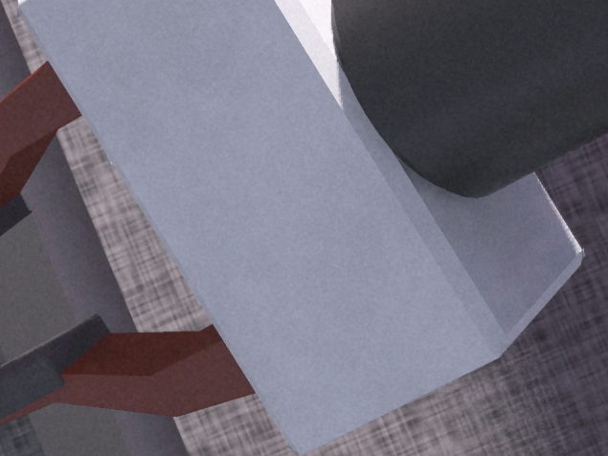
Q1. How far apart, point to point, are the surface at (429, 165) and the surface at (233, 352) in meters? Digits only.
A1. 0.062

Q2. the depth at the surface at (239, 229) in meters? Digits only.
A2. 0.698

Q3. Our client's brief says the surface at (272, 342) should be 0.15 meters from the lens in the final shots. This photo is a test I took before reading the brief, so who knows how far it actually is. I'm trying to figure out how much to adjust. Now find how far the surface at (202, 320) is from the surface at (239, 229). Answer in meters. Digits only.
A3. 1.037

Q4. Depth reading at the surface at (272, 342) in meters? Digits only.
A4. 0.705

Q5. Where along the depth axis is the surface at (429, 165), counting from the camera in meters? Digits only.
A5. 0.68

